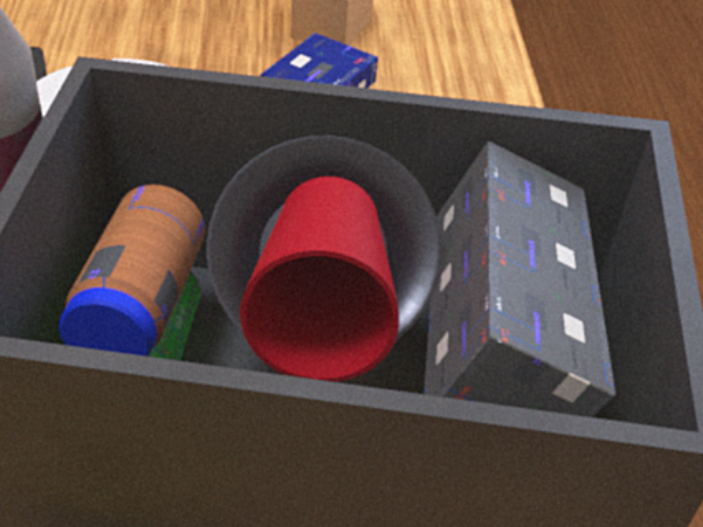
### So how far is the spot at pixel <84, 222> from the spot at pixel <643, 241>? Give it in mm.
approx. 361 mm

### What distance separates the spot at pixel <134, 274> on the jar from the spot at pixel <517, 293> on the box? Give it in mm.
approx. 218 mm

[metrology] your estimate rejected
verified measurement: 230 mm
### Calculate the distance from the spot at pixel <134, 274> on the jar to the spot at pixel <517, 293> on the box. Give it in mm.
230 mm

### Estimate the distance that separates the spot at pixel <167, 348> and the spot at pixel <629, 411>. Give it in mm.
approx. 302 mm

